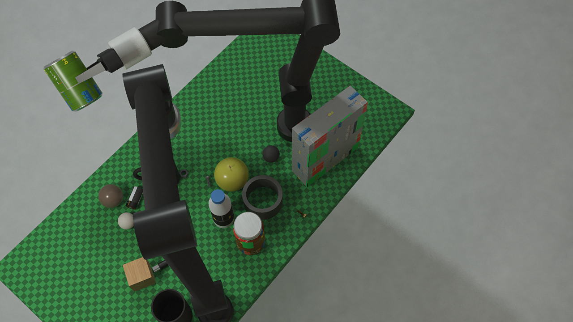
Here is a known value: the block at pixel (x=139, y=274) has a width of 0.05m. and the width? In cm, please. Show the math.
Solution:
Actual size ≈ 5.0 cm, as given
So the width is 5.0 cm.
